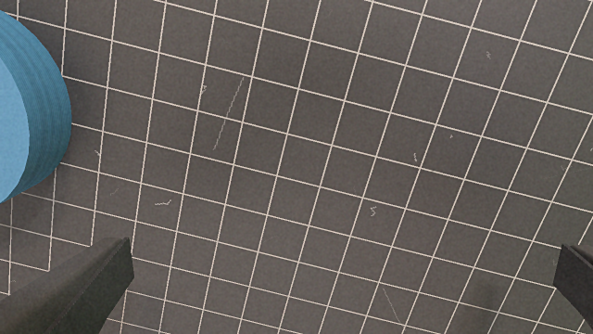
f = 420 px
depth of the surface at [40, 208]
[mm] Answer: Roughly 135 millimeters.
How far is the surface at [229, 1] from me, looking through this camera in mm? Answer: Maybe 112 millimeters.
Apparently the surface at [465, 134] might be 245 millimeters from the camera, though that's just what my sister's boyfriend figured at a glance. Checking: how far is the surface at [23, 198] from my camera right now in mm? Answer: 134 millimeters from the camera.
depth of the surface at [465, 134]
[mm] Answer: It's about 119 millimeters away.
